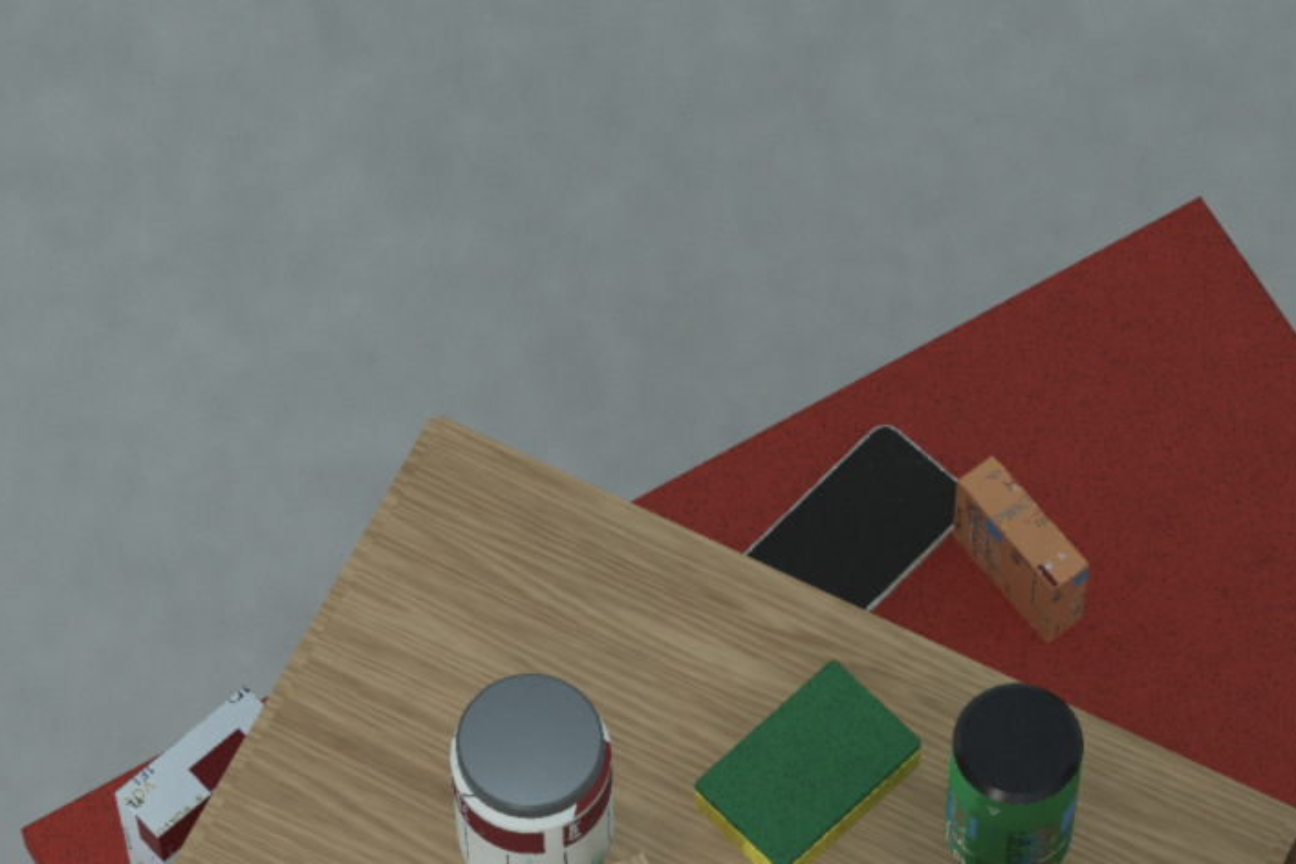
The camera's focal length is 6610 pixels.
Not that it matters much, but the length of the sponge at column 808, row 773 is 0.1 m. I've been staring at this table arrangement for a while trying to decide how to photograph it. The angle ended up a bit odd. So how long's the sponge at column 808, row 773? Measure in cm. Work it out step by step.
Real span ≈ 10.0 cm (as stated)
There's nothing to calculate: the length is 10.0 cm.
